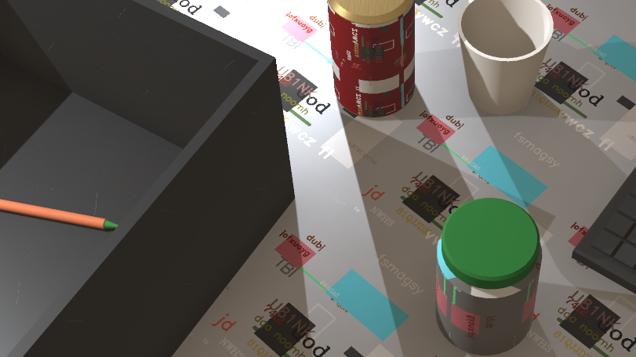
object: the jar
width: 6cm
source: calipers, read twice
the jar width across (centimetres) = 6
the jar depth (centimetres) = 75
